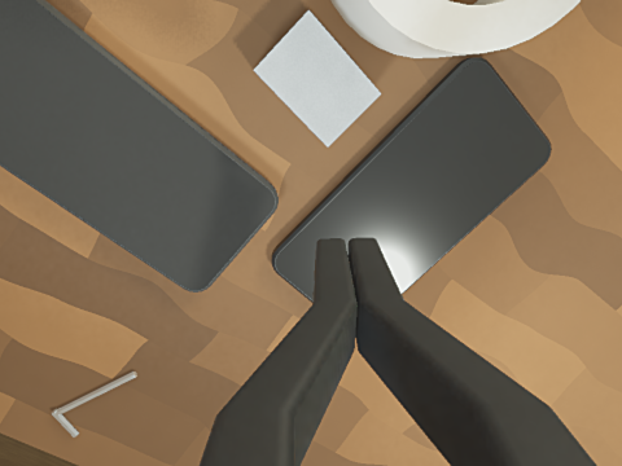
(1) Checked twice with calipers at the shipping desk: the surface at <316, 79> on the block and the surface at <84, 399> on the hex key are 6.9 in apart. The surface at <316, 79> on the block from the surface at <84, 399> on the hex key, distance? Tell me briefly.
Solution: 6.9 in
